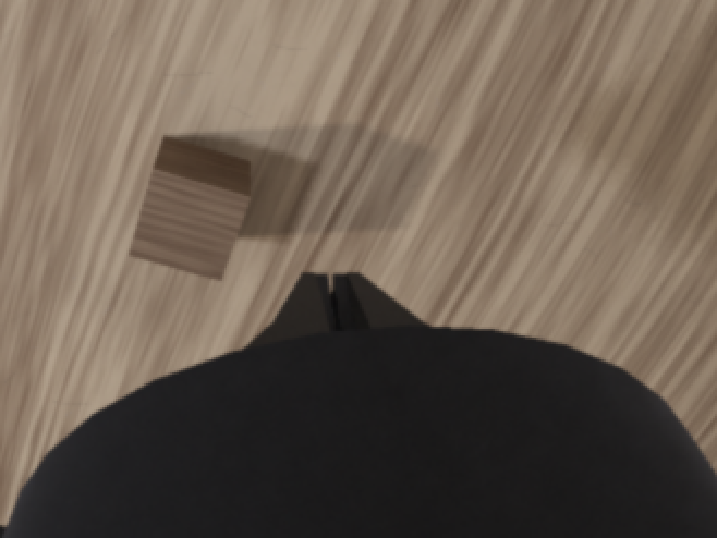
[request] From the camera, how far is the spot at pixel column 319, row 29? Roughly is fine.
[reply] Estimated at 22 cm.
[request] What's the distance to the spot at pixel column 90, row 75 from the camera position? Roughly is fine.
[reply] That's 21 cm.
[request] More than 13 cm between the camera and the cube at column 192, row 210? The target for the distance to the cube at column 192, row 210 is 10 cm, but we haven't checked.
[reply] yes
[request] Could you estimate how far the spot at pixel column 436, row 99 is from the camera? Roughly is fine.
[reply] I'd estimate 23 cm.
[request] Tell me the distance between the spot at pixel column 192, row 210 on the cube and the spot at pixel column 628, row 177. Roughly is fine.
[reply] I get 17 cm.
